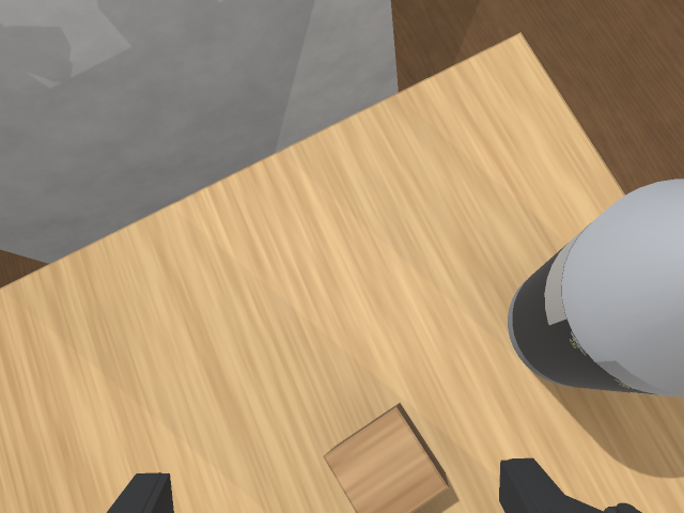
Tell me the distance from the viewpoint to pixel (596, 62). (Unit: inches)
I'd estimate 45.1 inches.
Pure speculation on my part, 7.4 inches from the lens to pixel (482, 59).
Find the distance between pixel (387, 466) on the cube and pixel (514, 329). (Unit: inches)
Somewhere around 3.5 inches.
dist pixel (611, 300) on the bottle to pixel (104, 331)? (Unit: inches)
About 10.5 inches, straight-line.
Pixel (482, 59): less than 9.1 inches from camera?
Nope
